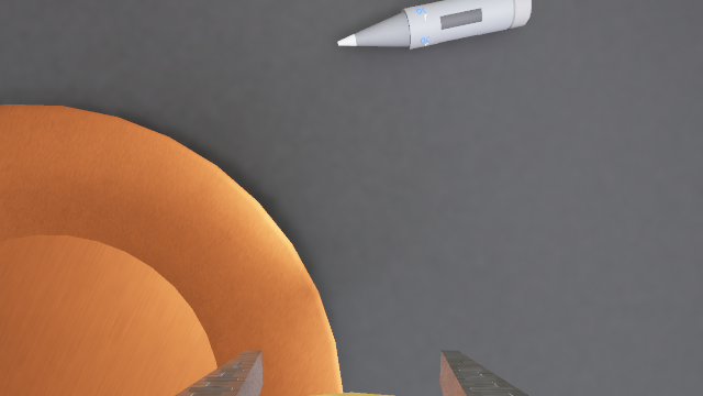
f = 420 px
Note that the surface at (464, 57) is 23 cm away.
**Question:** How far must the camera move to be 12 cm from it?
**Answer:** That would be 11 cm.

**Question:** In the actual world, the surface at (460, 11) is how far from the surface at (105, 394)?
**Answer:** It comes to 27.1 cm.

